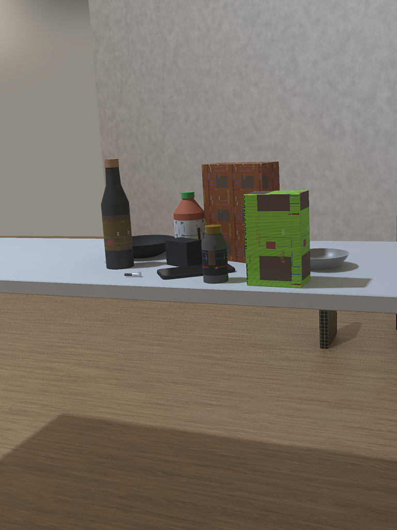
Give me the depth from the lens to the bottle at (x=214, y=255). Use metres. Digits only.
1.118
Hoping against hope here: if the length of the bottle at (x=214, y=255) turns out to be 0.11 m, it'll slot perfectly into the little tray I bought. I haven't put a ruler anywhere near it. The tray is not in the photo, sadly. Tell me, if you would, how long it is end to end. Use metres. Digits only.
0.107
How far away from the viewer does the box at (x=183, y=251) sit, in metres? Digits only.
1.276
